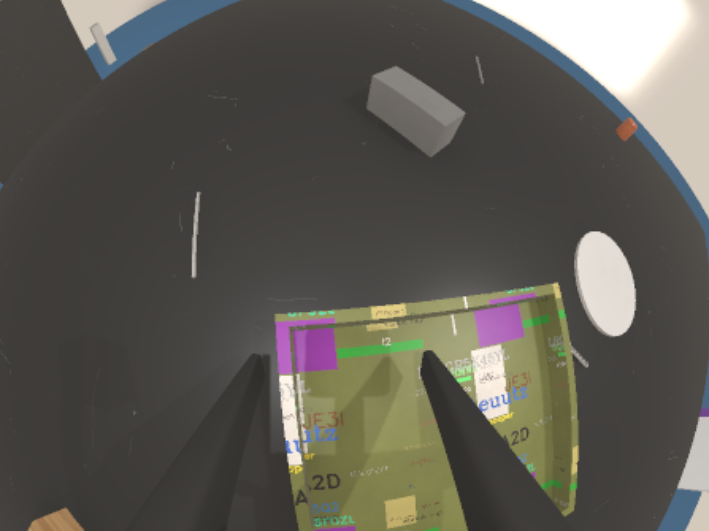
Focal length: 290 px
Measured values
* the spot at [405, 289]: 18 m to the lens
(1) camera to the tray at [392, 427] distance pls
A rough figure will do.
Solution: 15 cm.
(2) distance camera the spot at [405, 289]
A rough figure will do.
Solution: That 18 m doesn't fit this picture. I'd estimate 18 cm.
